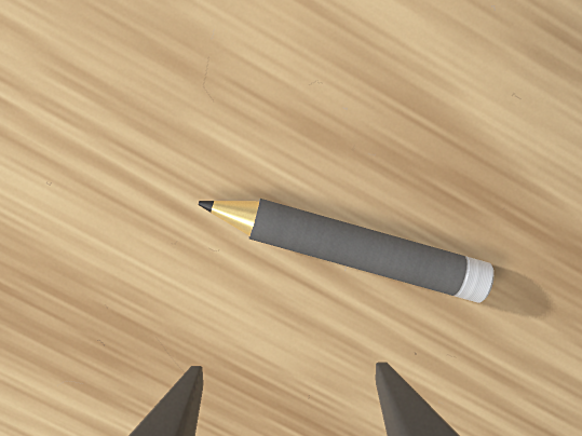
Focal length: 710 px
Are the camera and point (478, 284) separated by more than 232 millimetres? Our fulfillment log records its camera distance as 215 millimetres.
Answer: No
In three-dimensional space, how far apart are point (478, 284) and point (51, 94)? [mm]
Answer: 140
